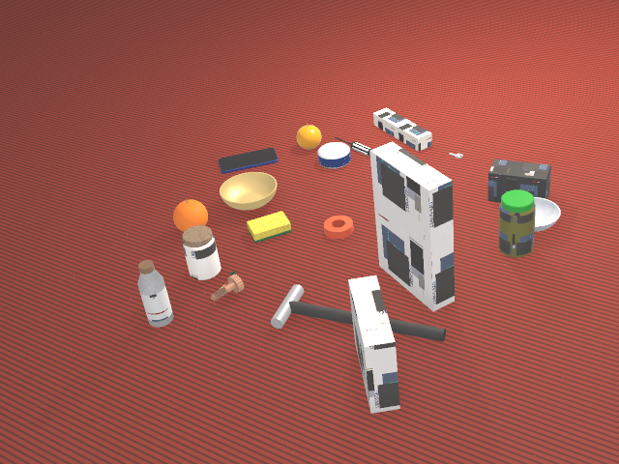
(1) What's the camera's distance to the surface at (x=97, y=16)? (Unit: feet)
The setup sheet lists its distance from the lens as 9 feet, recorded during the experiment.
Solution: 9 feet.
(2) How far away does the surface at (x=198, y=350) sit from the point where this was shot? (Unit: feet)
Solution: Roughly 4.5 feet.
